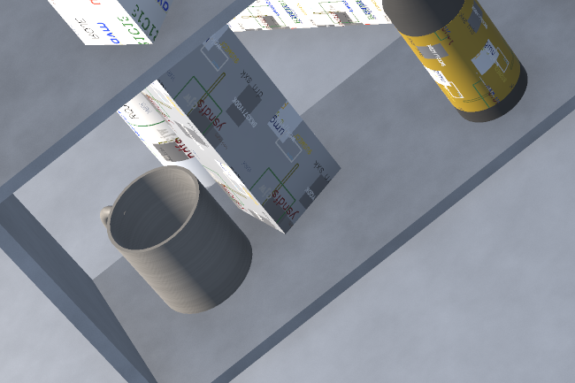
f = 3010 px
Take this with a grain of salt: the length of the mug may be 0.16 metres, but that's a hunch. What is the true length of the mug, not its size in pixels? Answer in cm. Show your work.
Depth ~ 252.2 cm
Endpoints: (130, 184), (230, 295)
Span in the image = sqrt((230 - 130)**2 + (295 - 184)**2) = 149 px
Actual span = depth * span in the image / focal length = 252.2 * 149 / 3010 = 12.5 cm
